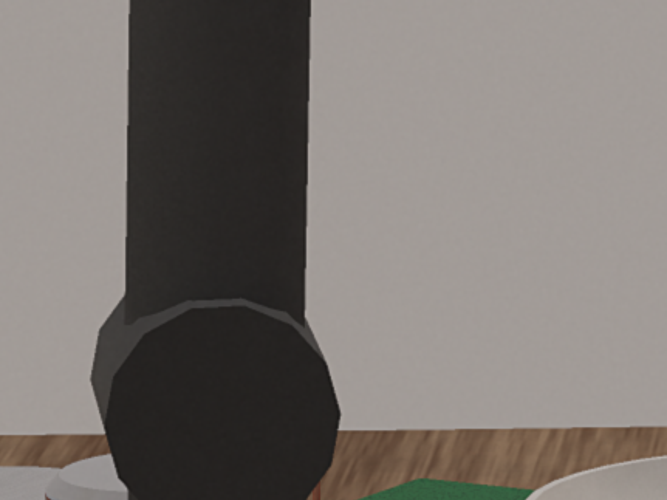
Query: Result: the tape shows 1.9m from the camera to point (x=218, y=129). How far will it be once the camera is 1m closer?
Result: It works out to 0.9m.
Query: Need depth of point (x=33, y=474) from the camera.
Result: 2.49m.
